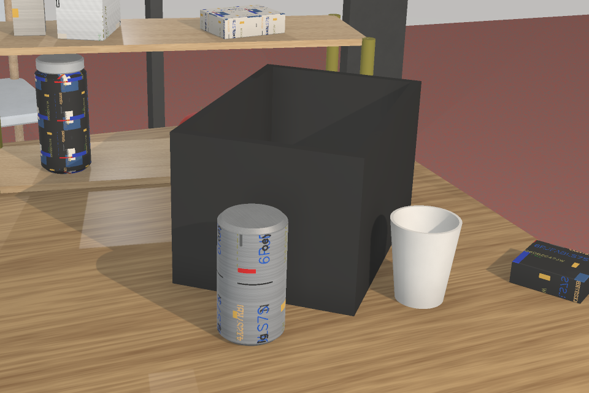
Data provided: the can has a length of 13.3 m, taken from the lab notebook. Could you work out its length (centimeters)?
About 13.3 centimeters, going by the photo. Is 13.3 m a typo?
